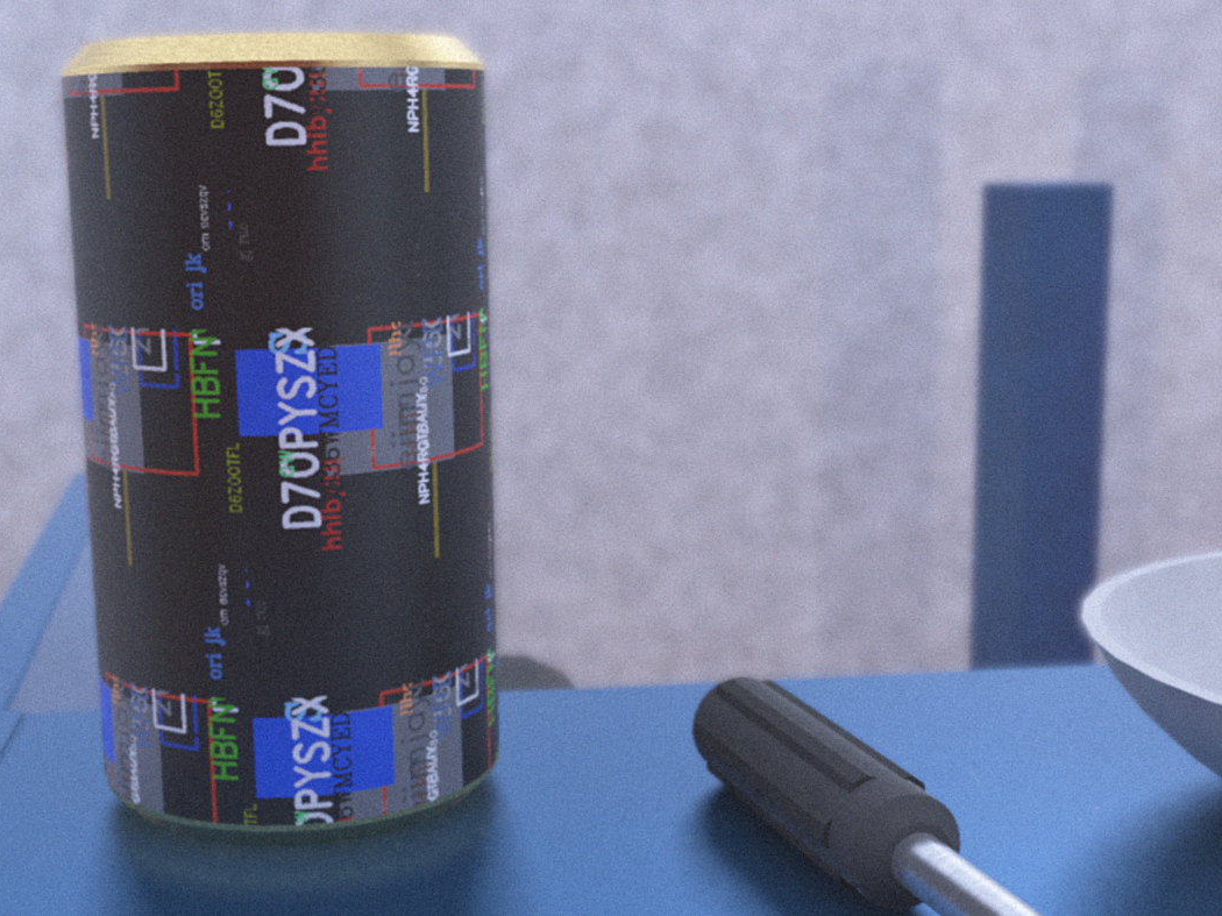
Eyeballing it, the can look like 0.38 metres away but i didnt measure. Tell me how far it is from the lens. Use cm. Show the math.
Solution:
True size ≈ 6.3 cm
Endpoints: (84, 444), (493, 433)
Apparent size = √((493 − 84)² + (444 − 433)²) = 409 px
Focal length ≈ 1790 px
Distance = focal length × true size / apparent size = 1790 × 6.3 / 409 = 27.6 cm
